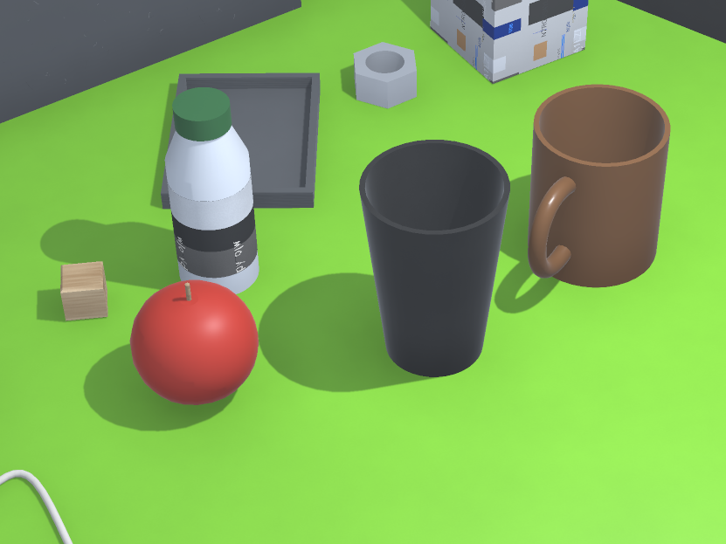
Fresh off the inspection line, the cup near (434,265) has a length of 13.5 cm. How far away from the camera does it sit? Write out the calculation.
Actual size = 13.5 cm, as given
Opposite edges: (426, 140), (465, 369)
Size in the image = sqrt((465 - 426)^2 + (369 - 140)^2) = 232 px
Focal length: about 1770 px
Distance from the camera = focal length * actual size / size in the image = 1770 * 13.5 / 232 = 103.0 cm
